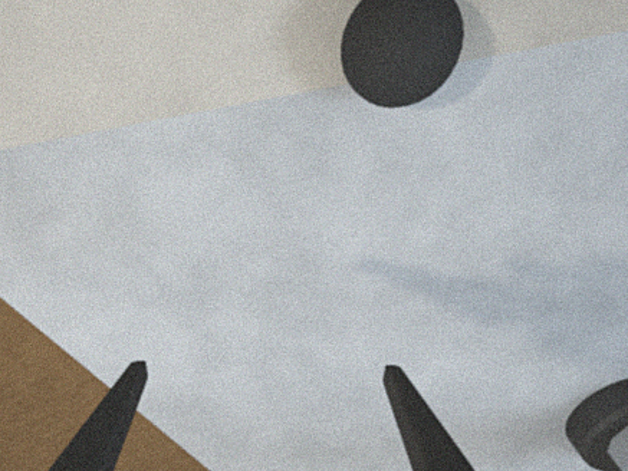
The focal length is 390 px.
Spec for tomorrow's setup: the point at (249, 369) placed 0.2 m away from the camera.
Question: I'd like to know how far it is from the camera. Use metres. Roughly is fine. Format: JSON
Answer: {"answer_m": 0.27}

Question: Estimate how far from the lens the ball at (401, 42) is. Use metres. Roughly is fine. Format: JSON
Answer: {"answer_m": 0.14}

